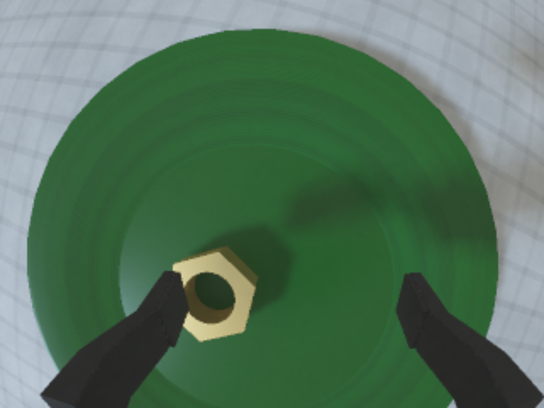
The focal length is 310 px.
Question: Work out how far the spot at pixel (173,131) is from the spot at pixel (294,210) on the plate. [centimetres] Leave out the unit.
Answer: 7.3

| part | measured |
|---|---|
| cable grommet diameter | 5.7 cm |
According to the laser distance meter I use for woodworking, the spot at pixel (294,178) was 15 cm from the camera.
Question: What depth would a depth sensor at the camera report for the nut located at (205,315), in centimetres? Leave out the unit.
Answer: 13.9

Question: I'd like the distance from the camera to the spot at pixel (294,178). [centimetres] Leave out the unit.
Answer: 15

